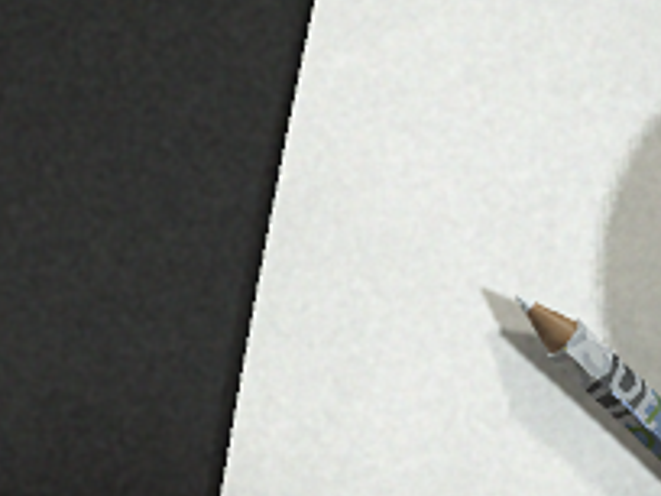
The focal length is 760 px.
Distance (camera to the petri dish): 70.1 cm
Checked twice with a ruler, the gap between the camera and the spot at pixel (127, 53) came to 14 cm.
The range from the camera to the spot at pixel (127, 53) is 14 cm.
